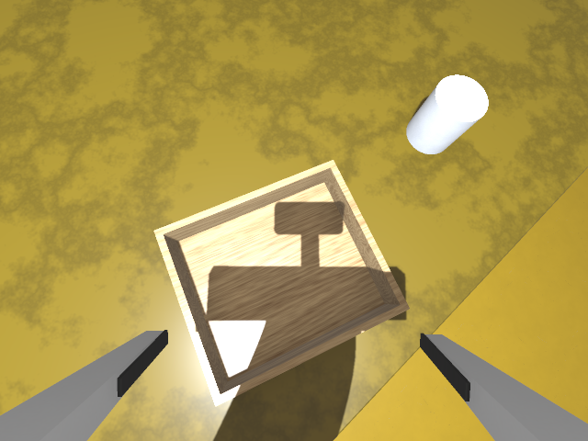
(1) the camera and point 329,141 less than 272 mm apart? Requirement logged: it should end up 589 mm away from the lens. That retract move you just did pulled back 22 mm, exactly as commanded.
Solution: No
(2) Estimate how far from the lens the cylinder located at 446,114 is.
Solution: 331 mm
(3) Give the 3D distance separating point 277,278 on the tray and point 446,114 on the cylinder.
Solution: 265 mm
